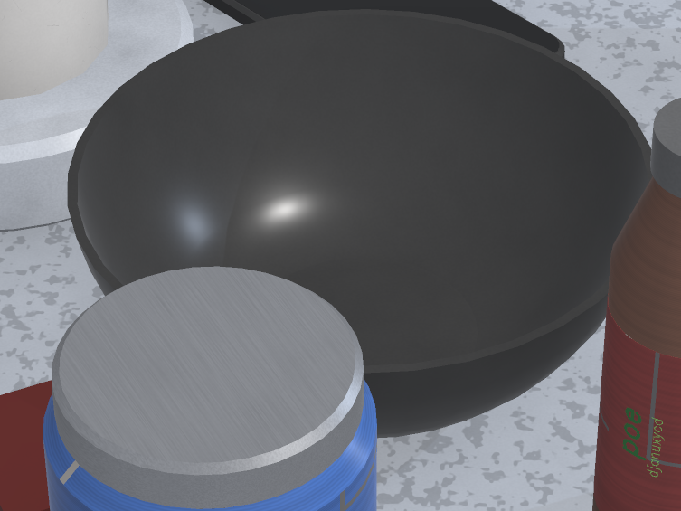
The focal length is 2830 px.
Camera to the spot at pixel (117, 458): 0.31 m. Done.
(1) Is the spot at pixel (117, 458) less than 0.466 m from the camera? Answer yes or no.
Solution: Yes.
